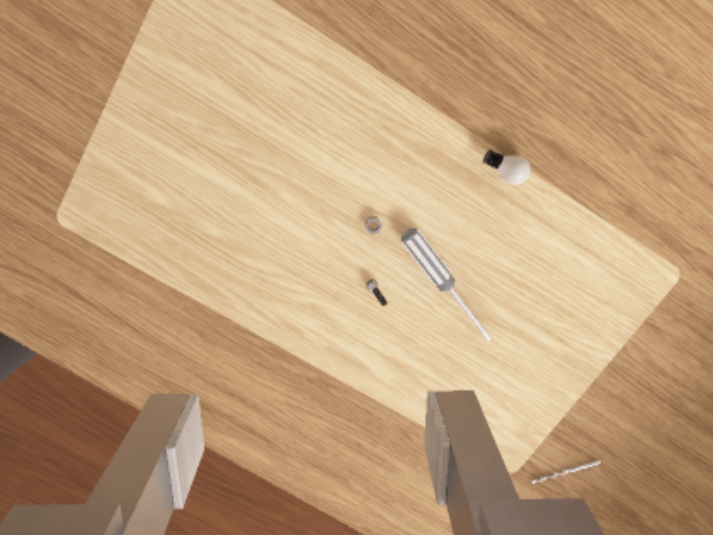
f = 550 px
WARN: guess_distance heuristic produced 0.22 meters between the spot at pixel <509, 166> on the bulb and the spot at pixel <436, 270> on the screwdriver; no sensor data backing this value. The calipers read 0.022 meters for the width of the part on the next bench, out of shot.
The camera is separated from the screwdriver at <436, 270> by 0.459 meters.
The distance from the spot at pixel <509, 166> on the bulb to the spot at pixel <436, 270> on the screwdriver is 0.1 meters.
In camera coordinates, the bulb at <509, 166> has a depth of 0.432 meters.
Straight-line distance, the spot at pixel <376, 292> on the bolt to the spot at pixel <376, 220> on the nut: 0.062 meters.
